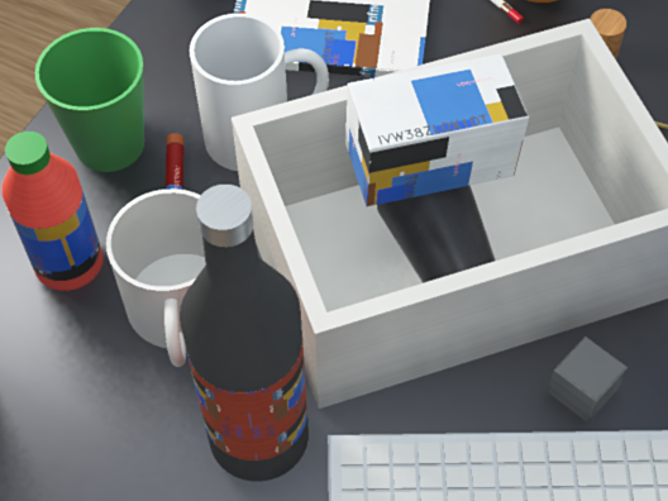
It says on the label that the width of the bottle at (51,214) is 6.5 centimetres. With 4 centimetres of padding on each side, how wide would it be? 14.5 centimetres
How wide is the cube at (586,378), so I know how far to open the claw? approximately 4.9 centimetres
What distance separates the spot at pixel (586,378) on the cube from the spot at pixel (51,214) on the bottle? approximately 47.7 centimetres
